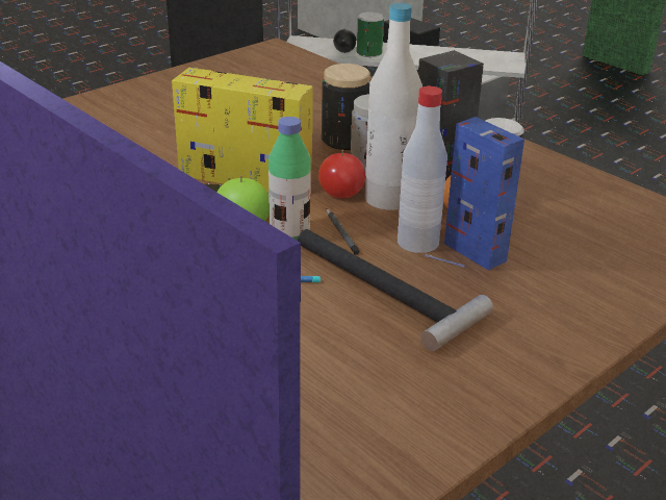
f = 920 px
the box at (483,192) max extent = 0.19 m
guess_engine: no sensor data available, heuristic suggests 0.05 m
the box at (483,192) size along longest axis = 0.19 m
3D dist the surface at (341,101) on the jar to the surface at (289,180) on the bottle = 0.31 m
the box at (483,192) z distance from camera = 1.22 m
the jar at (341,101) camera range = 1.51 m
